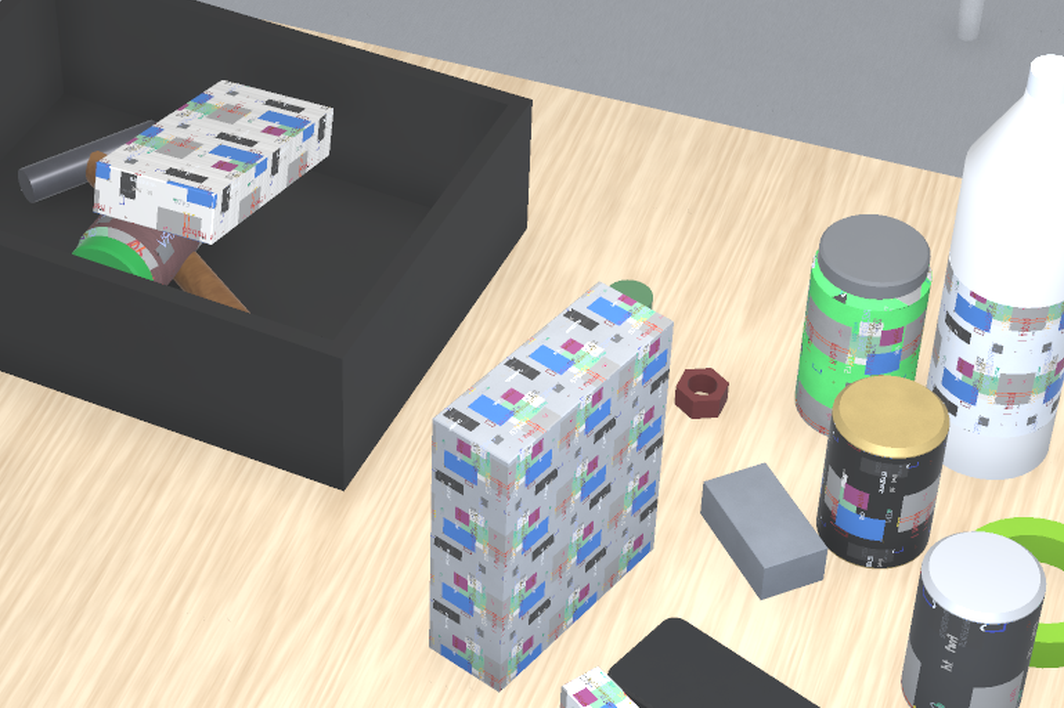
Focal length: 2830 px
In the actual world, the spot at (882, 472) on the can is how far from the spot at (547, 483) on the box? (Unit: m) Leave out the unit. 0.24
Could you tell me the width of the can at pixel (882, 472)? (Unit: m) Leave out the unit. 0.07
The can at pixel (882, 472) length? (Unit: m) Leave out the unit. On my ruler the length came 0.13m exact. 0.13
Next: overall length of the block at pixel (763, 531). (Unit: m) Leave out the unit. 0.09
